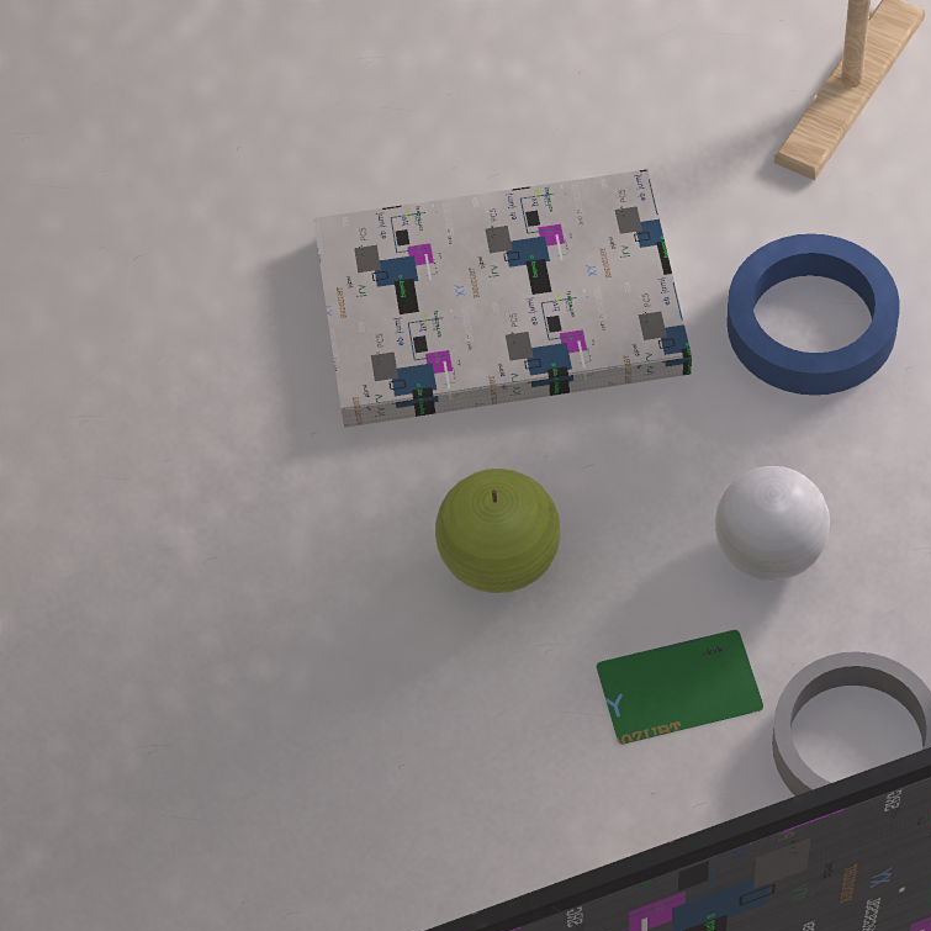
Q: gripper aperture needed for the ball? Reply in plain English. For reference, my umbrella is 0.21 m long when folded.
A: Looks like 0.06 m.
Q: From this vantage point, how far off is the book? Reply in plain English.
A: Approximately 1.58 m.
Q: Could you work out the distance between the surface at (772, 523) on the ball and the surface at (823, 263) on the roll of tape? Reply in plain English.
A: My estimate is 0.23 m.
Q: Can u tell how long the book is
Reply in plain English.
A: Around 0.22 m, longest side.
